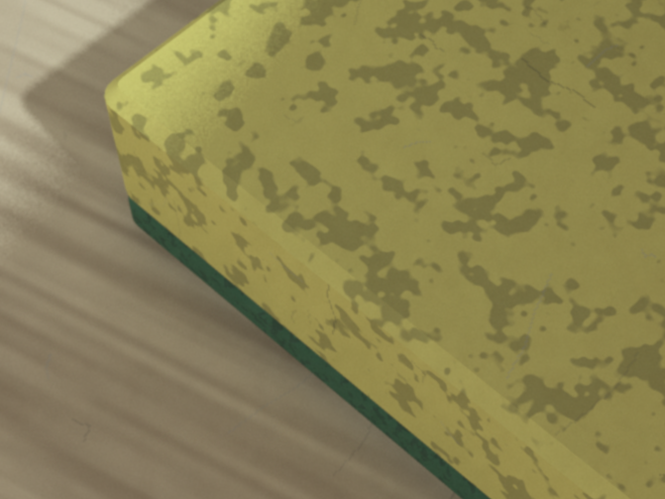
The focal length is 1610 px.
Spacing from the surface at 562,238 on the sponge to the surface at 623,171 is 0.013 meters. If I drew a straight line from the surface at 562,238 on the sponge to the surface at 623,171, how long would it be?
0.013 meters
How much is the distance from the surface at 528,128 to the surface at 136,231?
Approximately 0.061 meters
